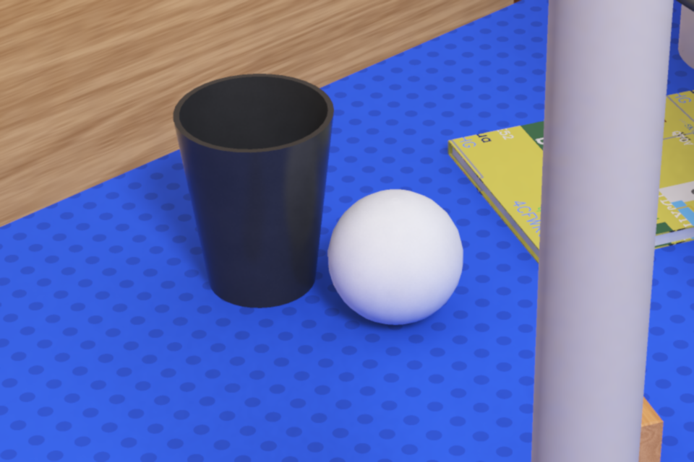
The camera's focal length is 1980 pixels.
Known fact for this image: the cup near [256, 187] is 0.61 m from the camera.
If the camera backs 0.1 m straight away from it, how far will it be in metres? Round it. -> 0.71 m
